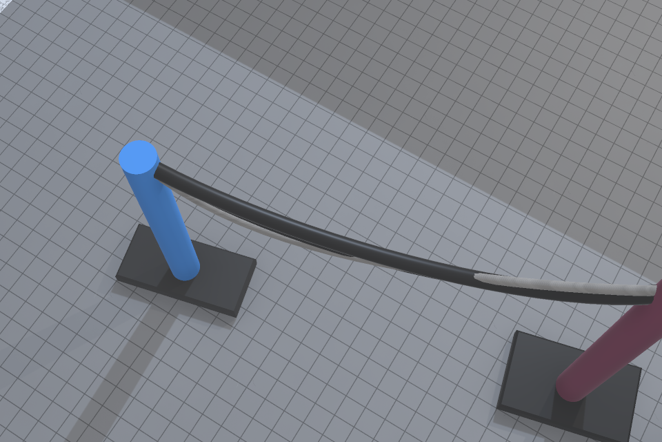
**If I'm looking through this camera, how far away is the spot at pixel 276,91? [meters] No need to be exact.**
0.88

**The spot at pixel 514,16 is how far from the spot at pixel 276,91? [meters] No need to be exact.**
0.27

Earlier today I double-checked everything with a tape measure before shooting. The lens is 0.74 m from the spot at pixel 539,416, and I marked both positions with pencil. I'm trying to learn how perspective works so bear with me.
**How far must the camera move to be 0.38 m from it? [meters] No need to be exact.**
0.36

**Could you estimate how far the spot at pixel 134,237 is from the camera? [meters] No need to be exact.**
0.8

